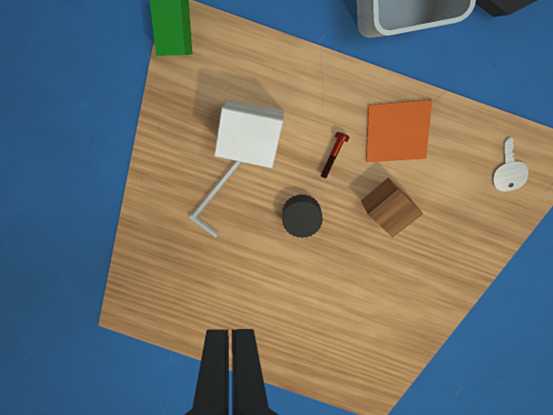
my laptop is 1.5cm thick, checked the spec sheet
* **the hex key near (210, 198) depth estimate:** 32.6cm
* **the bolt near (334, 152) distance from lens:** 30.4cm
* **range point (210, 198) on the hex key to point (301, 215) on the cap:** 8.4cm
